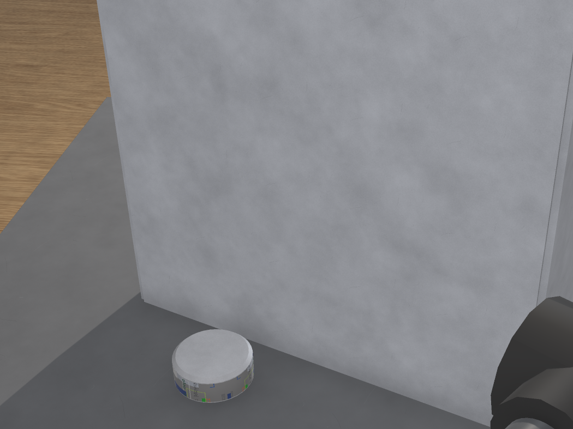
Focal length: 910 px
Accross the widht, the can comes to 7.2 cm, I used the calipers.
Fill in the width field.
7.2 cm

